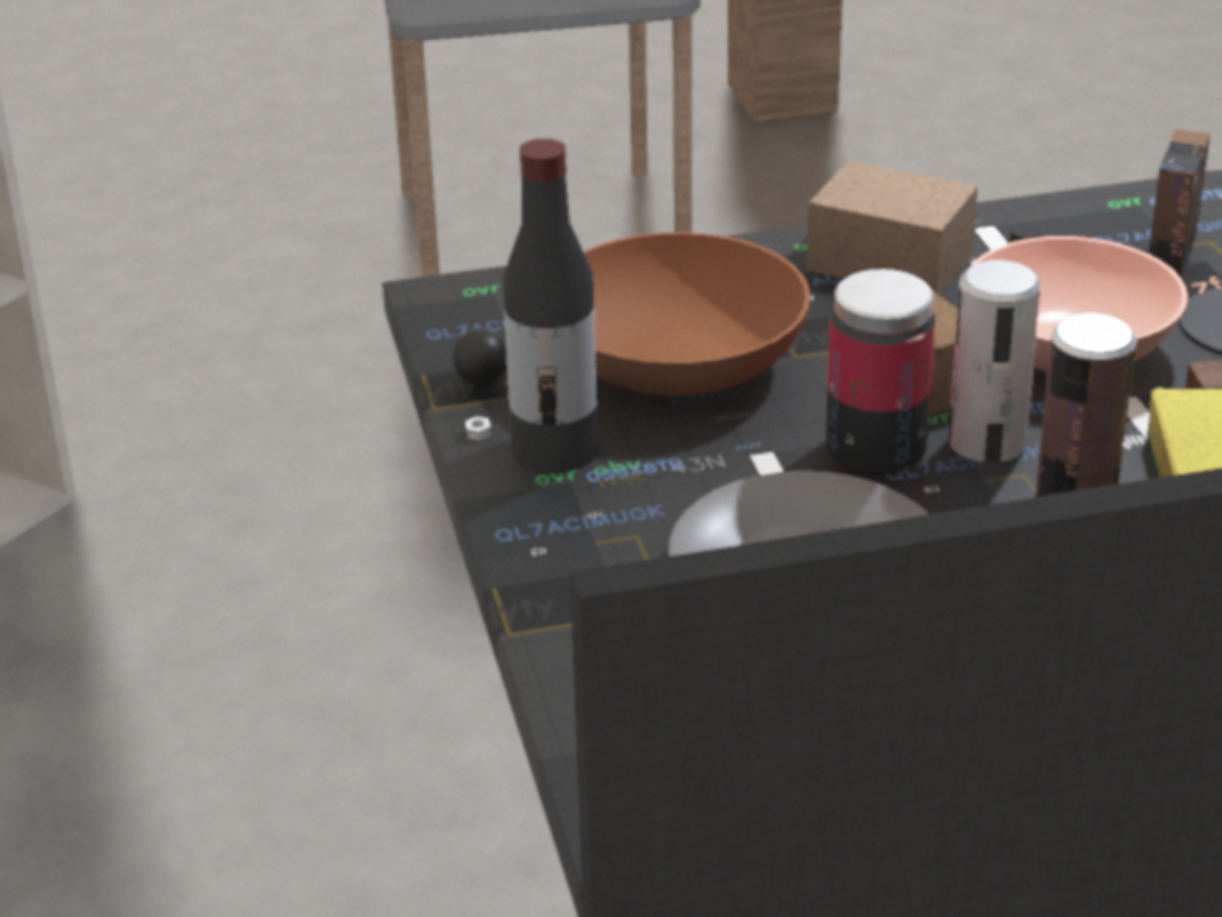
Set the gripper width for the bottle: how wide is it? 0.06 m
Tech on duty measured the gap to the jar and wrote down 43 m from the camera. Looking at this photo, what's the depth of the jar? That 43 m doesn't fit this picture. I'd estimate 1.47 m.
